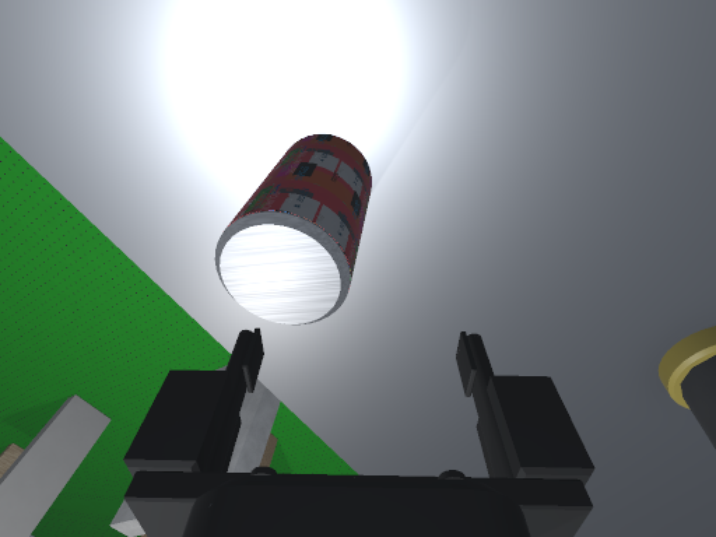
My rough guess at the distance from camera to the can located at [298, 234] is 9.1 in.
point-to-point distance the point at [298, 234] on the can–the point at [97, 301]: 74.8 in
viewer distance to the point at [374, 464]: 19.6 in
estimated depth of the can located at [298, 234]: 6.9 in
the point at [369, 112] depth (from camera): 10.2 in
